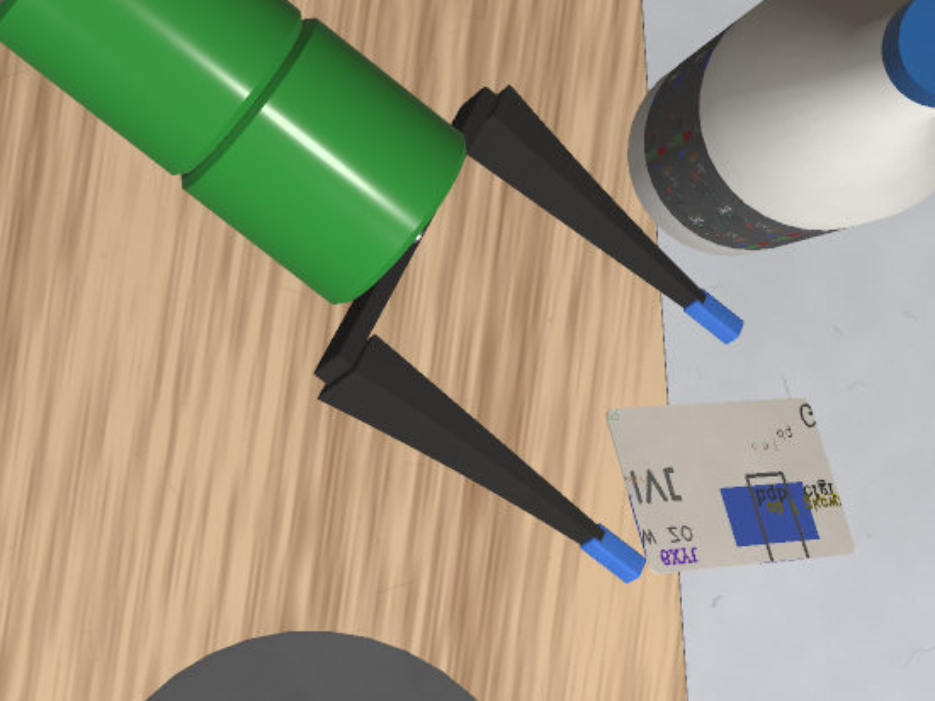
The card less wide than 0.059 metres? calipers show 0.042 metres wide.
yes
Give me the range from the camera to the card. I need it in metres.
0.604
